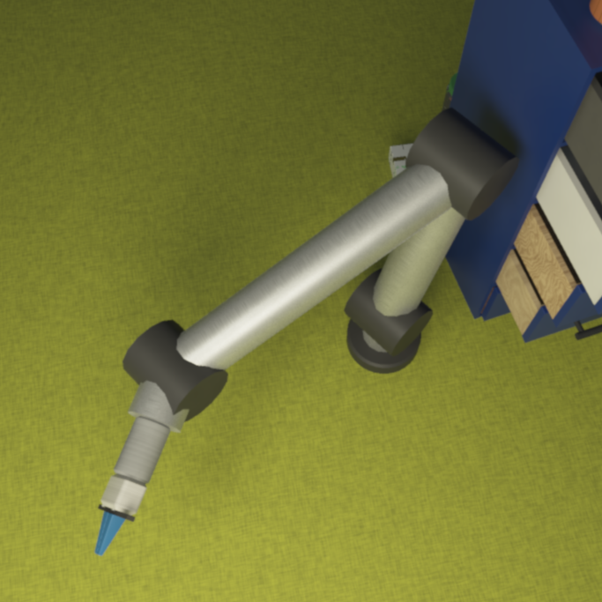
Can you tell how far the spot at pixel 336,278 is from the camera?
89 cm

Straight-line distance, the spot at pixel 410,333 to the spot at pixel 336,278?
23.7 cm

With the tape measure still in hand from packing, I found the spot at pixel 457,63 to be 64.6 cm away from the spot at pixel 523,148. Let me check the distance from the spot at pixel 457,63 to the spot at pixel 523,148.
64.6 cm

